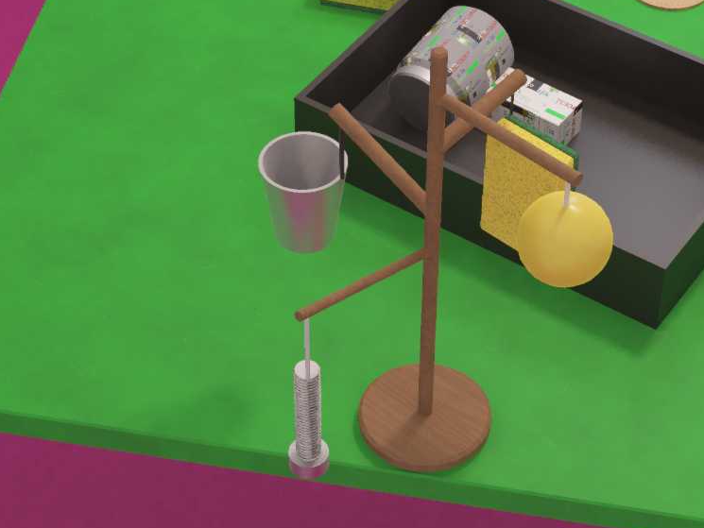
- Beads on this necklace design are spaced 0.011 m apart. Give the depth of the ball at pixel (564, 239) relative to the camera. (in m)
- 1.38 m
